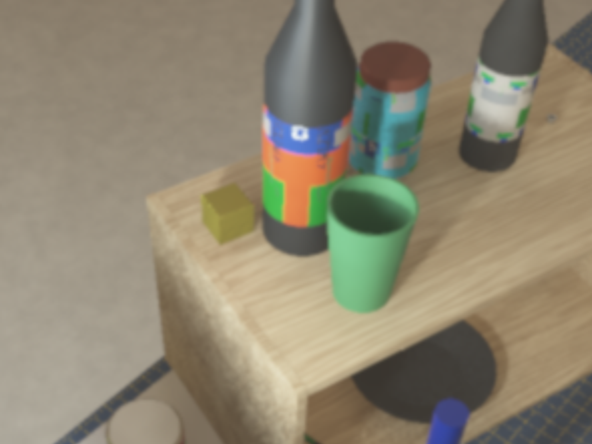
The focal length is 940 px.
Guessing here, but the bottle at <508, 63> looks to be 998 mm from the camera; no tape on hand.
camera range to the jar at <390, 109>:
892 mm.
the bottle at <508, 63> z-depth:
885 mm.
